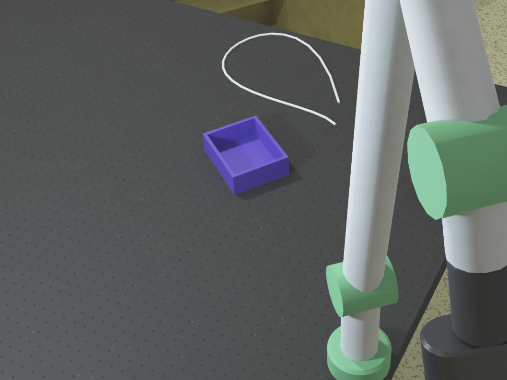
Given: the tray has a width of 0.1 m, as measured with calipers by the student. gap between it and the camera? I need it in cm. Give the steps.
Real size = 10.0 cm (given)
Edge pixels: (214, 165), (276, 142)
Apparent size = sqrt((276 - 214)^2 + (165 - 142)^2) = 66 px
Focal length ≈ 840 px
Distance = focal length * real size / apparent size = 840 * 10.0 / 66 = 127.3 cm
